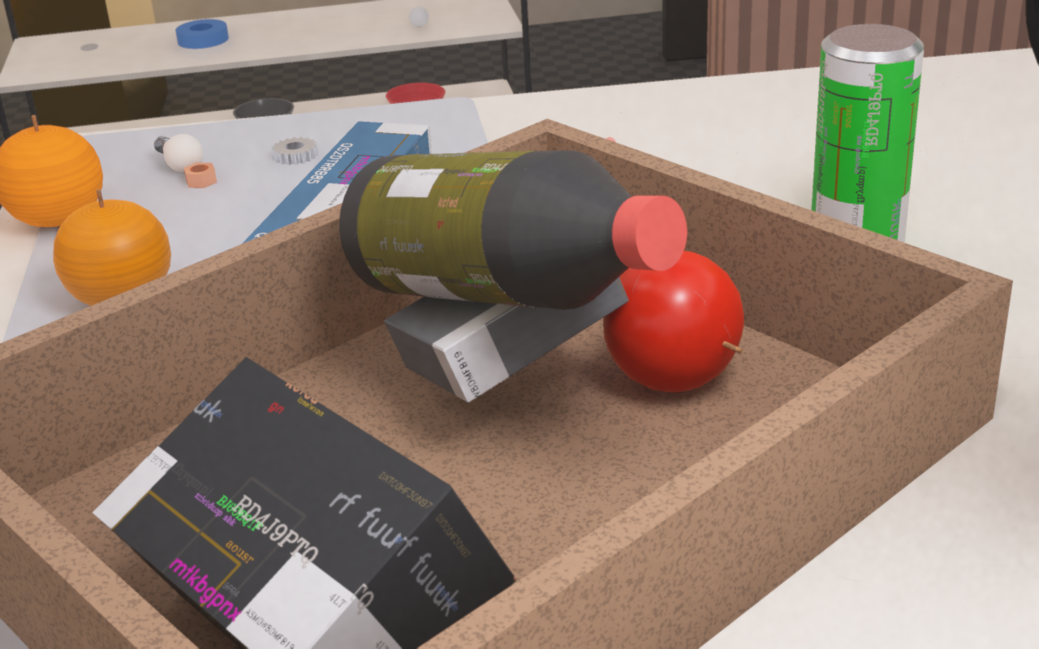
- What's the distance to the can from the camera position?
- 74 cm
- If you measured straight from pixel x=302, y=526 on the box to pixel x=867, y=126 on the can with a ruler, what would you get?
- 39.8 cm
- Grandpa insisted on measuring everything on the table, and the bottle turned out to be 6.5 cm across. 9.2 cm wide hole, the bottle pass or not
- yep
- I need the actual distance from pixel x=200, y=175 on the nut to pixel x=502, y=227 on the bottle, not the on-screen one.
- 40.9 cm
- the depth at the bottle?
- 57.6 cm
